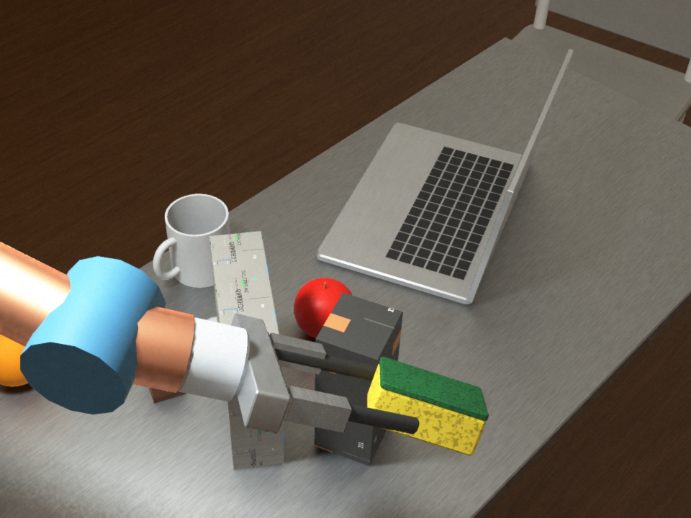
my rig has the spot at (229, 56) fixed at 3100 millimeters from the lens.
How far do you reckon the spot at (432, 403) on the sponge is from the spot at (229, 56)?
2435 millimeters
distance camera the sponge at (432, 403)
826 millimeters
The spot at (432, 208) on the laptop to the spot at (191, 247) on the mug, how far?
363 millimeters
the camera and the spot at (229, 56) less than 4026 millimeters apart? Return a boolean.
True
